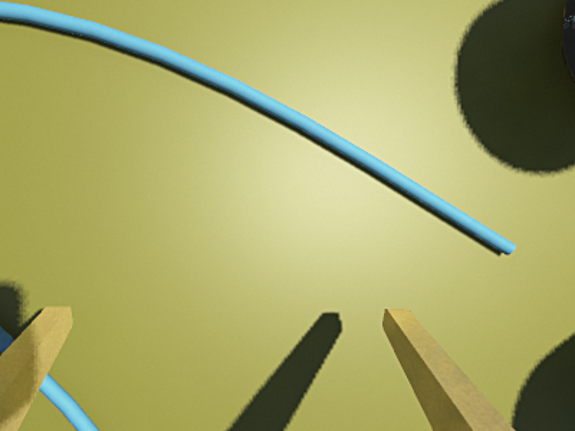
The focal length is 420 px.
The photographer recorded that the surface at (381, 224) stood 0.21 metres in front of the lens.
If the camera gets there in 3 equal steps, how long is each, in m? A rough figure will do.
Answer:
0.07 metres
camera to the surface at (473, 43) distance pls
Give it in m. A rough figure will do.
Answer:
About 0.23 metres
